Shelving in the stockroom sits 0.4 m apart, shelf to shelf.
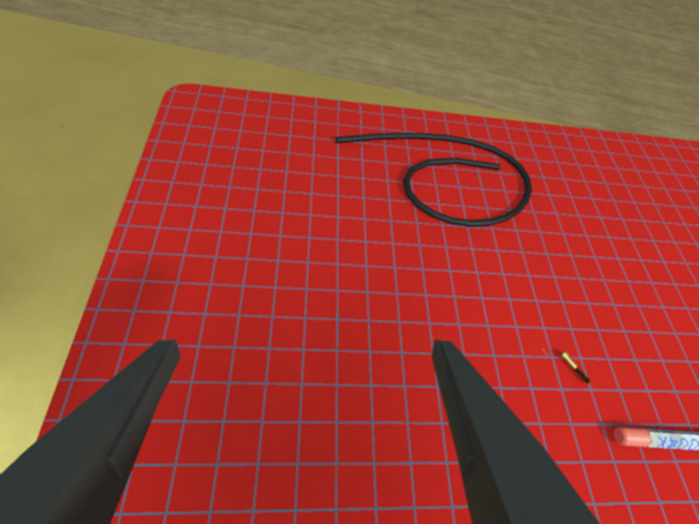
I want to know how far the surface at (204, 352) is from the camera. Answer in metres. ~0.19 m
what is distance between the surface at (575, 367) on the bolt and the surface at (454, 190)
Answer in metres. ~0.14 m
